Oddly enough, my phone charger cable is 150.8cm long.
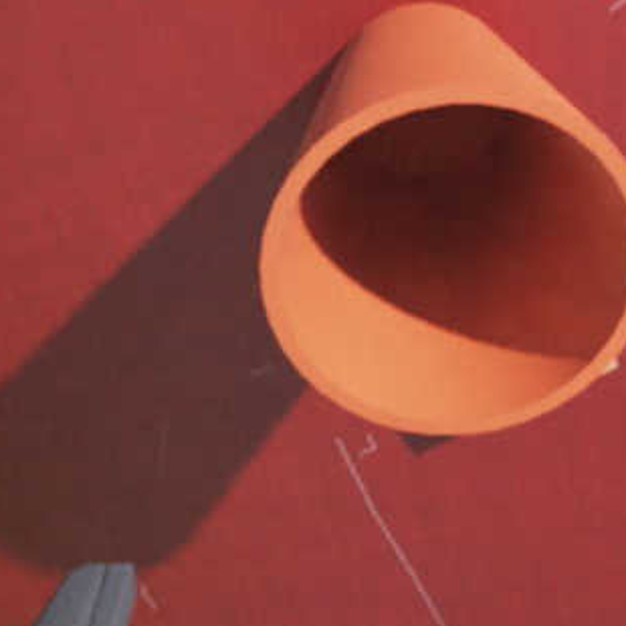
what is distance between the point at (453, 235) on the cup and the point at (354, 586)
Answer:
16cm
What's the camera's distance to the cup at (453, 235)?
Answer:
24.1cm
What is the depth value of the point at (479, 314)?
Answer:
21.3cm
